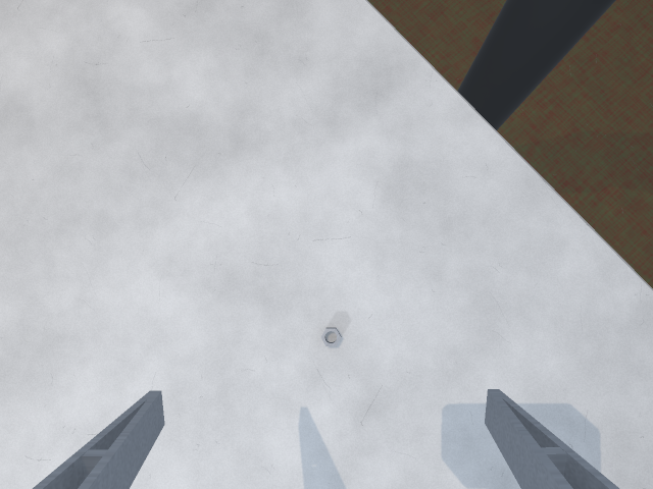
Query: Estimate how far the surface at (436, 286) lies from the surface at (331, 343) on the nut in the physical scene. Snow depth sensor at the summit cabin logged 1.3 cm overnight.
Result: The distance is about 6.7 cm.
